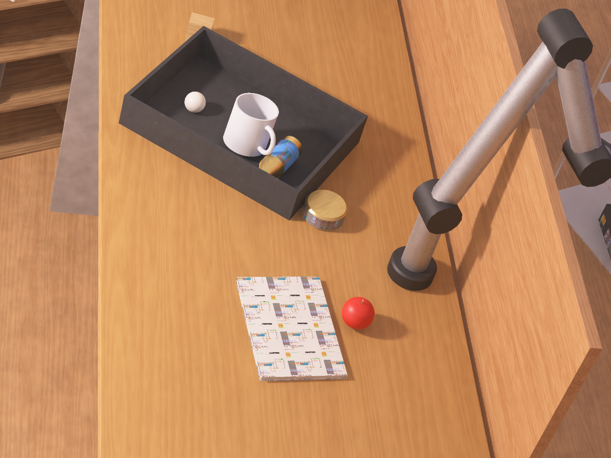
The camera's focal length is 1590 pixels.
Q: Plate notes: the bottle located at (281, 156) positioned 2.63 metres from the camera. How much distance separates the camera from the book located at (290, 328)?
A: 2.42 metres
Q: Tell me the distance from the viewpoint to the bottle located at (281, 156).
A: 2.63 metres
